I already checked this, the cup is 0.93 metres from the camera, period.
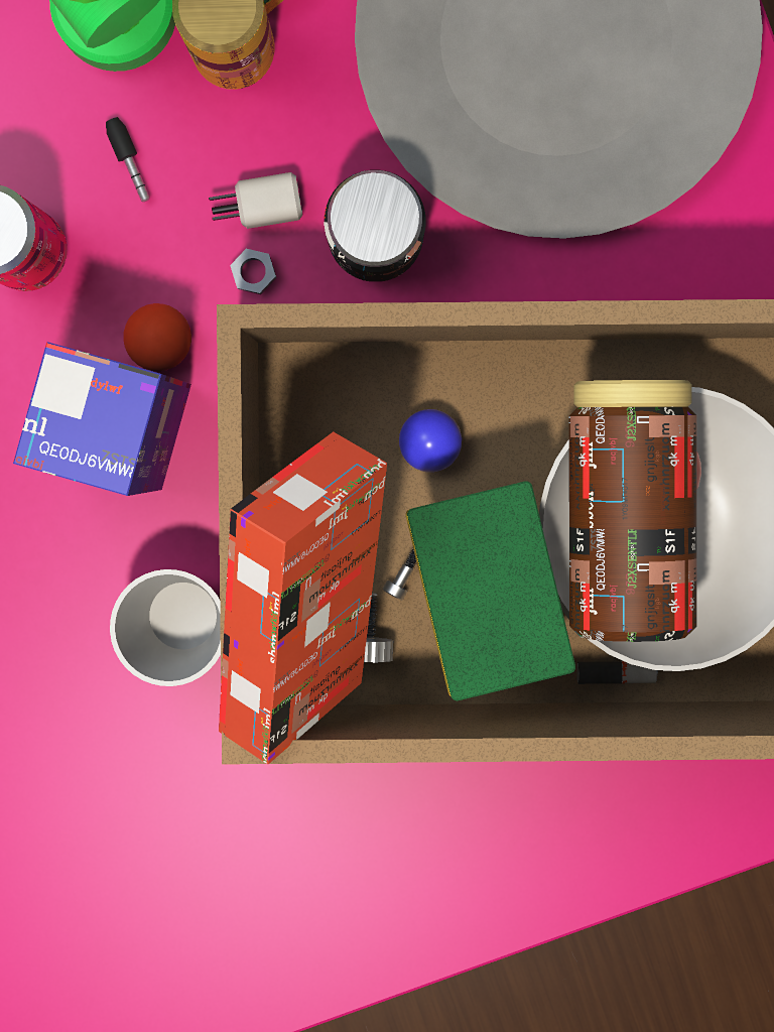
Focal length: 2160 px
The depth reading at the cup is 0.93 metres.
